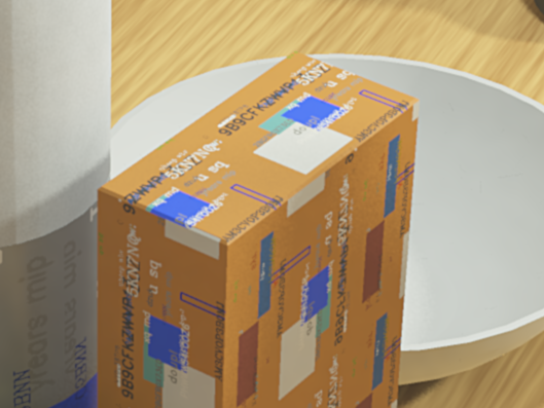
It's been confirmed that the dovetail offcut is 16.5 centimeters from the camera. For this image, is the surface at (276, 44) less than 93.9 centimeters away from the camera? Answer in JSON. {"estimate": false}
